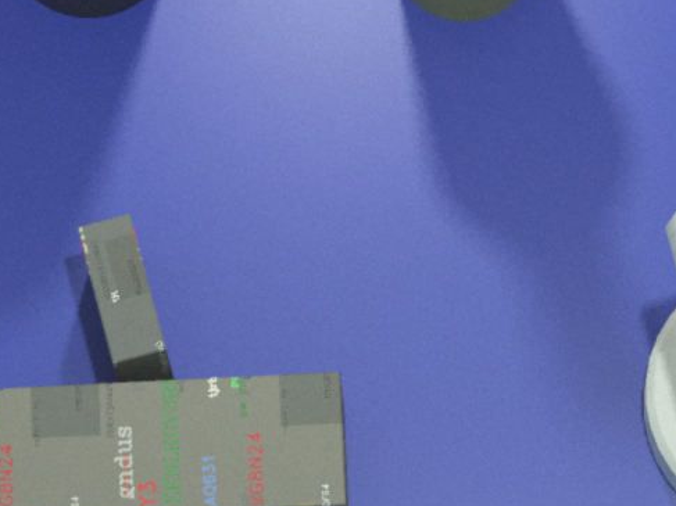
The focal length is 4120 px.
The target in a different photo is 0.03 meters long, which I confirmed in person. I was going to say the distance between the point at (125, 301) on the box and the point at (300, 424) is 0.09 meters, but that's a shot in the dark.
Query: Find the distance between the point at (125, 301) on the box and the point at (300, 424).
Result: Approximately 0.11 meters.
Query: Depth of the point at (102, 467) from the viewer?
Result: Approximately 2.05 meters.
